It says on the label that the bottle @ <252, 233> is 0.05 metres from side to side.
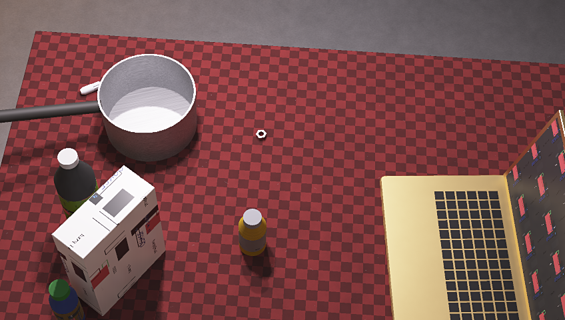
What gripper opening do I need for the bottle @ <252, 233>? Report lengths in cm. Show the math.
Real size ≈ 5.0 cm (from the question)
So the width is 5.0 cm.
